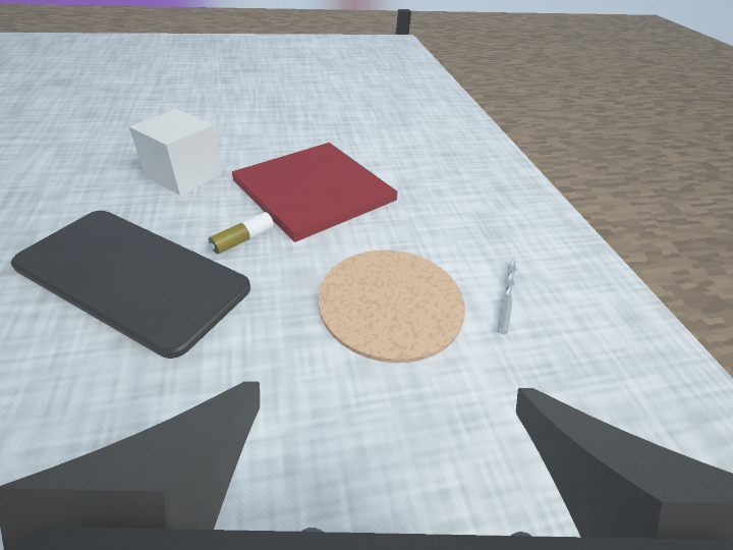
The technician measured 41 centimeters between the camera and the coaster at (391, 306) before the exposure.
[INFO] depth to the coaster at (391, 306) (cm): 41
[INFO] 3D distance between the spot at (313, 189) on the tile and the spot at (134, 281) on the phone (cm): 22.4
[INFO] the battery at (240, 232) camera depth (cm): 45.6
